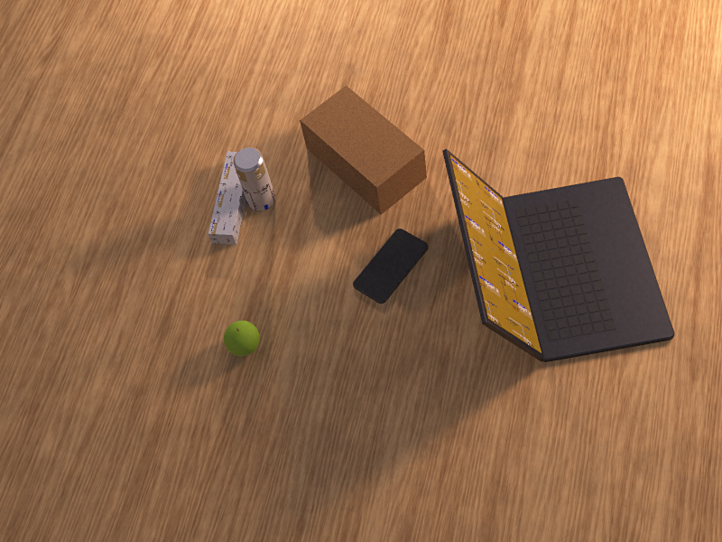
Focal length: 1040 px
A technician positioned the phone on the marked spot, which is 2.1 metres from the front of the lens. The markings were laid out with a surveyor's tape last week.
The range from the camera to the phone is 2.1 metres.
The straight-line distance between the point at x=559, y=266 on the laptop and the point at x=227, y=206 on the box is 0.7 metres.
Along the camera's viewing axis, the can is 2.1 metres out.
